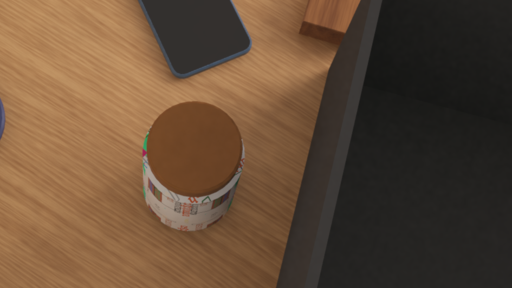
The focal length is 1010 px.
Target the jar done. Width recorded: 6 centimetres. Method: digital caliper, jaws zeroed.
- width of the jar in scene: 6 centimetres
